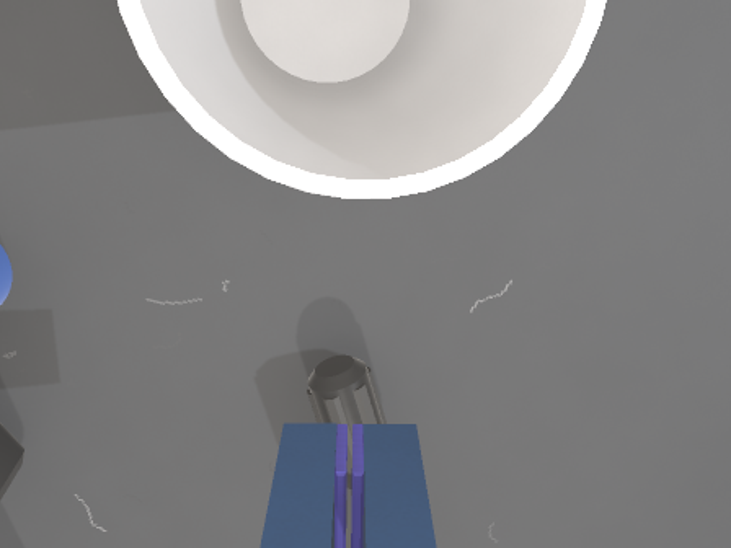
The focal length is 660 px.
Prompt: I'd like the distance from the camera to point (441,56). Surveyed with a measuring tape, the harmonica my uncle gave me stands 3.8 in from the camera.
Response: 5.6 in

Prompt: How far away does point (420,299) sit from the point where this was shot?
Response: 8.1 in

